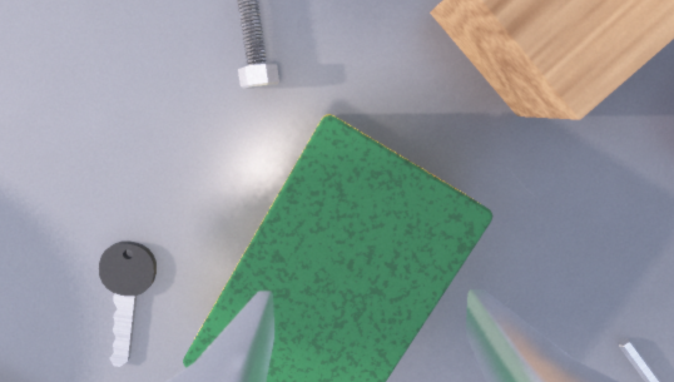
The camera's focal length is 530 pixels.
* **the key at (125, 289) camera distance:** 21 cm
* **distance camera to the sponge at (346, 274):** 18.1 cm
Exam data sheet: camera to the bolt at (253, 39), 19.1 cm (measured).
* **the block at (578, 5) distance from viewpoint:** 15 cm
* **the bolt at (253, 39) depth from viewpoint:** 19.1 cm
